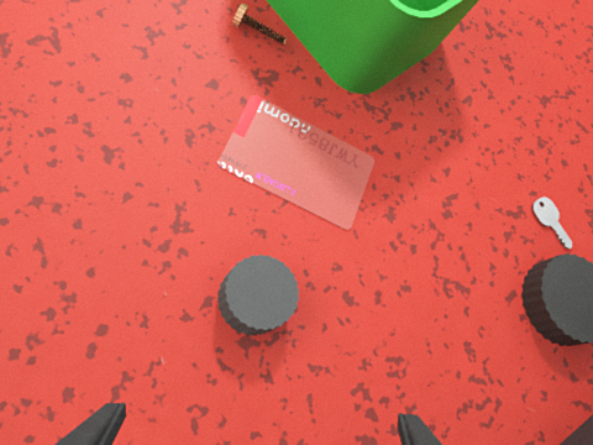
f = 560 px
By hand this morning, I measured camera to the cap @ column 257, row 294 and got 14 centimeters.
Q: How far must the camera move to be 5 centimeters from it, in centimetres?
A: 9
